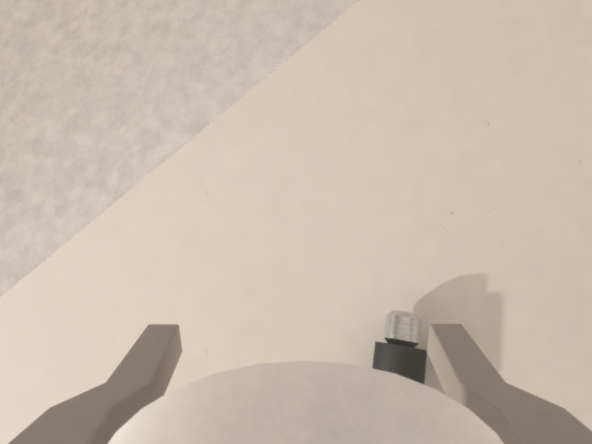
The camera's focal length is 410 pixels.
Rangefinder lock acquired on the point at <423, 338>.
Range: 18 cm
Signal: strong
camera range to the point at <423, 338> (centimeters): 18
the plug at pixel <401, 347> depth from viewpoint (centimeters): 16
